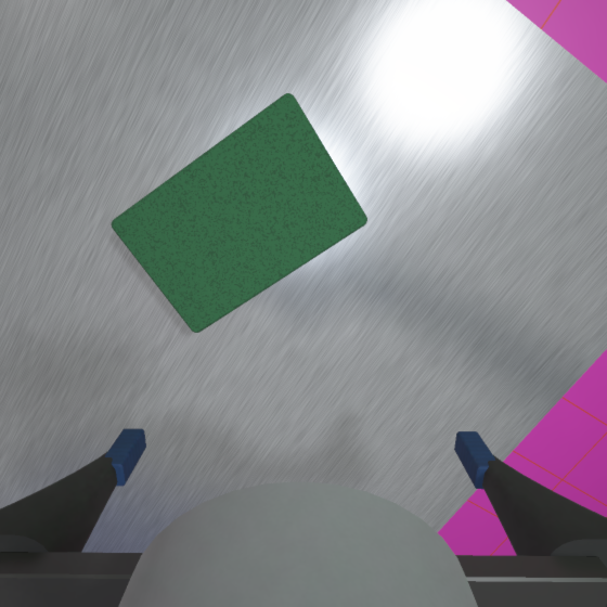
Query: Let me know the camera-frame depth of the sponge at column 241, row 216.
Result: around 17.4 centimeters
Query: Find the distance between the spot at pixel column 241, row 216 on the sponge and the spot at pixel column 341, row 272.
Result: around 6 centimeters
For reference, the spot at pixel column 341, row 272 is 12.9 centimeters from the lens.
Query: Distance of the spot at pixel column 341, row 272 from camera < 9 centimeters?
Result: nope
